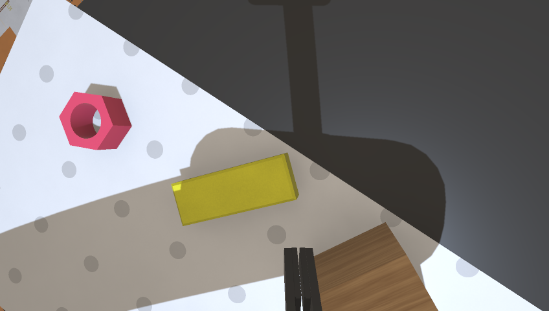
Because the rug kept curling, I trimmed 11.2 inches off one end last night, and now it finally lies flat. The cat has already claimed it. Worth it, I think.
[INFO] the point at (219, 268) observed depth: 7.2 inches
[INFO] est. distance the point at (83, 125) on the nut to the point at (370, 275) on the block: 7.3 inches
